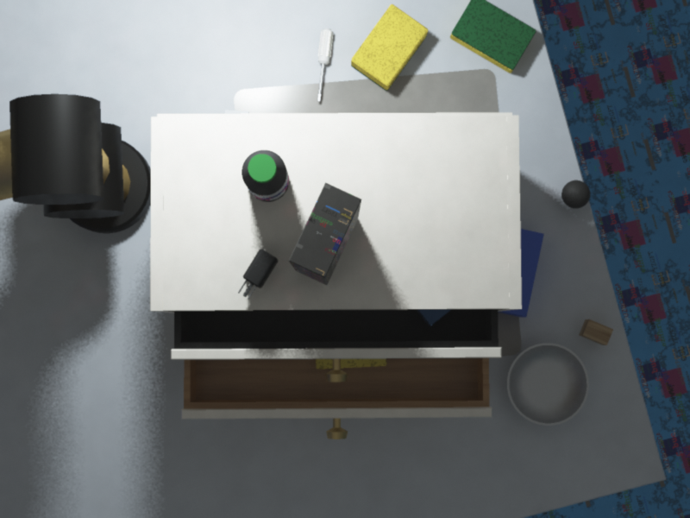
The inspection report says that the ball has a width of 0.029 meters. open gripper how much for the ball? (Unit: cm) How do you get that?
Physical size = 2.9 cm (as stated)
No estimate is needed, so the answer is 2.9 cm.
